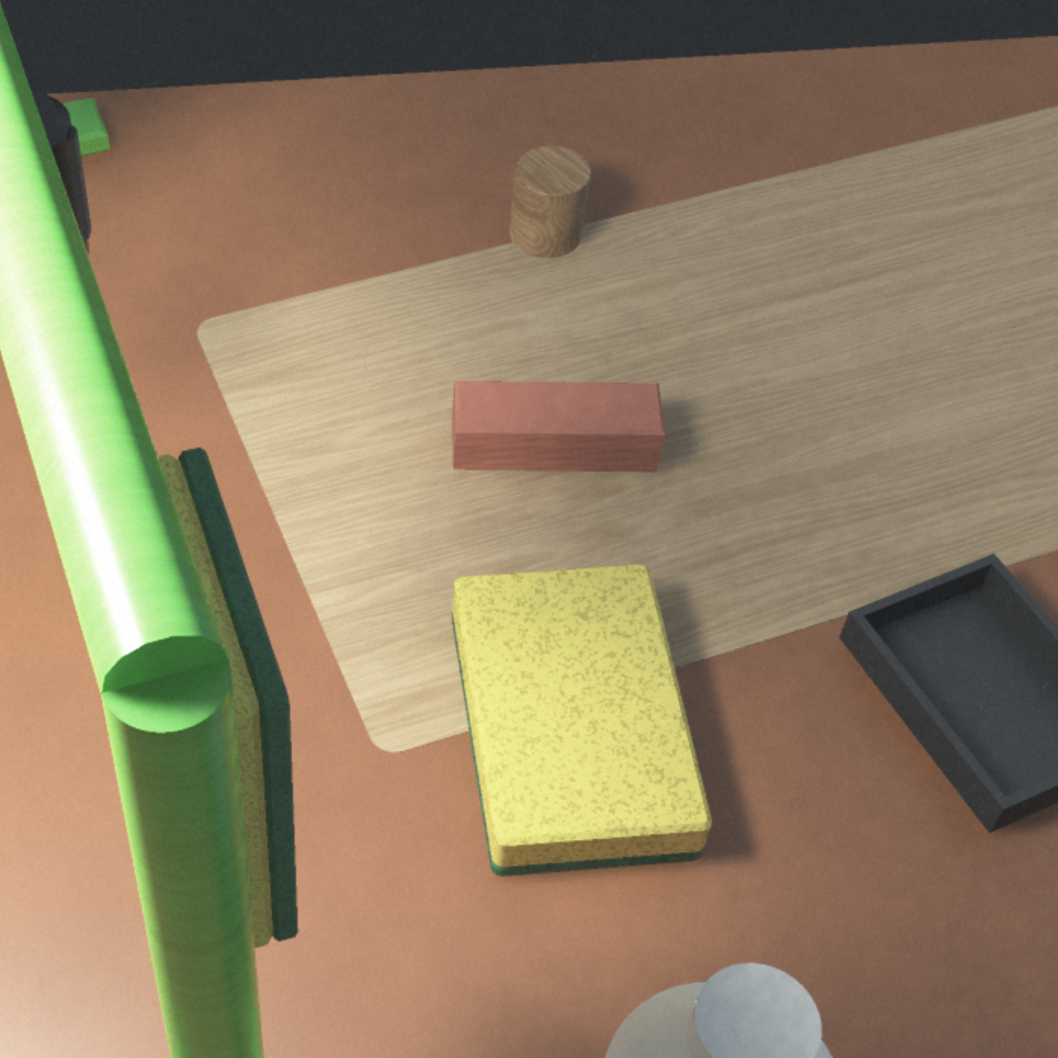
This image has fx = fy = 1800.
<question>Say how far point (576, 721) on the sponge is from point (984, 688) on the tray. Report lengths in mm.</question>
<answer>161</answer>
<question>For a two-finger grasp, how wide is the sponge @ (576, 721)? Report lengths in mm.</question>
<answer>77</answer>
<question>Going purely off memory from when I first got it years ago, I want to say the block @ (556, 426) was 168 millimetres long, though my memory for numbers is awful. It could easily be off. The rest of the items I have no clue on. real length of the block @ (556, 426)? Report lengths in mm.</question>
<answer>85</answer>
